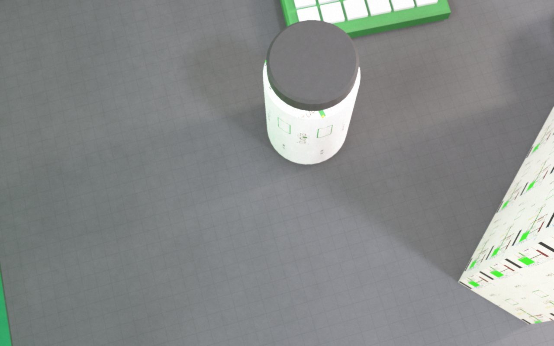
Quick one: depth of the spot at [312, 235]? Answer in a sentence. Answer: The spot at [312, 235] is at a depth of 474 mm.
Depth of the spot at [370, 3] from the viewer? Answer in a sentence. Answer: The distance from the camera to the spot at [370, 3] is 510 mm.
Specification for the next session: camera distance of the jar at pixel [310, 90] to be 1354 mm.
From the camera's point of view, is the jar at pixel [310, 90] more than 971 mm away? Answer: nope
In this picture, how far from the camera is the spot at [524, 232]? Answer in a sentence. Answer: Along the camera's viewing axis, the spot at [524, 232] is 355 mm out.
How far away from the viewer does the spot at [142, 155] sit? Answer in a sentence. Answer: Seen from the camera, the spot at [142, 155] lies at a depth of 493 mm.
